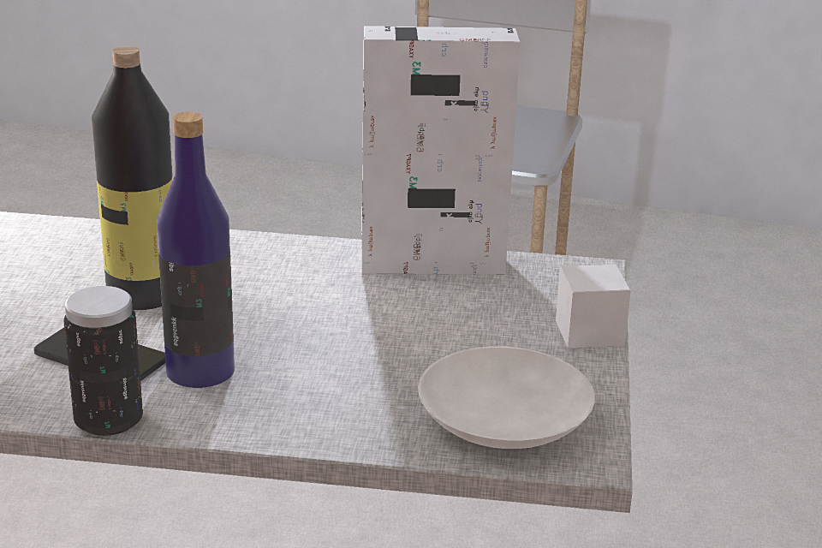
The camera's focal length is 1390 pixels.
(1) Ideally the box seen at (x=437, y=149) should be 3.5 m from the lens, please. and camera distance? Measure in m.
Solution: 1.7
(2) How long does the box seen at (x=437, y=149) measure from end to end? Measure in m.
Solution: 0.31
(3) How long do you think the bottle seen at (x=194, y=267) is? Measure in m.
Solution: 0.31
